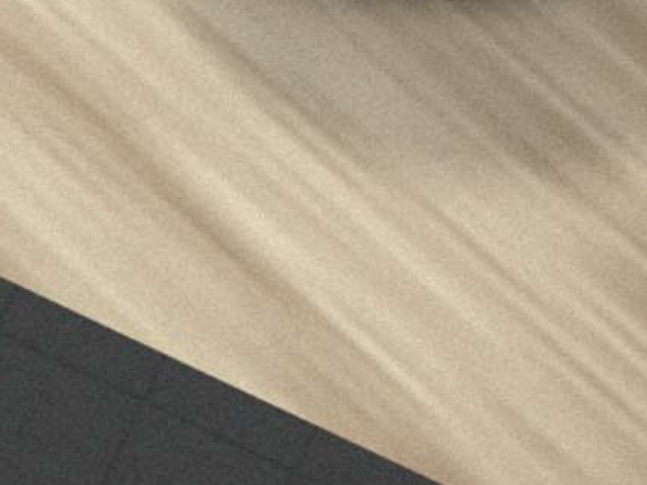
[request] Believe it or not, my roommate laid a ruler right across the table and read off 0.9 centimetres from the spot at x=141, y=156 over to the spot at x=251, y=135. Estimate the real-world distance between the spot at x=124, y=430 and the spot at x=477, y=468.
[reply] Roughly 2.8 centimetres.
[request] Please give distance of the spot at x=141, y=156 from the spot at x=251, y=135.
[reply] 0.9 centimetres.
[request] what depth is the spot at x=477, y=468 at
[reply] Roughly 21.8 centimetres.
